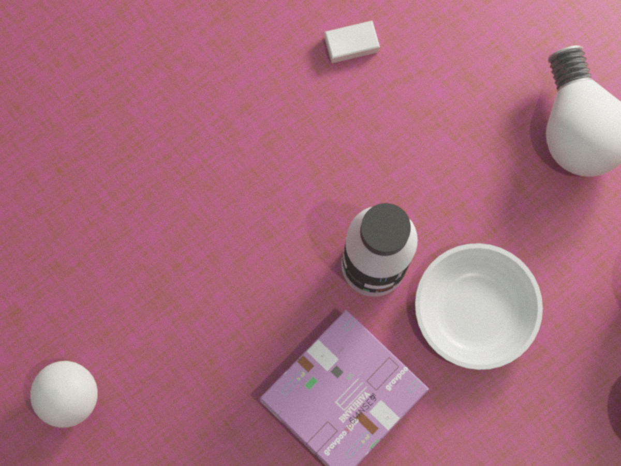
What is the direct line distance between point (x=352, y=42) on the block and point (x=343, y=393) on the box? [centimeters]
Looks like 24.9 cm.

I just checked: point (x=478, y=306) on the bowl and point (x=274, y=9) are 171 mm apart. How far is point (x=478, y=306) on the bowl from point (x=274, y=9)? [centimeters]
17.1 cm, going by the figure you gave.

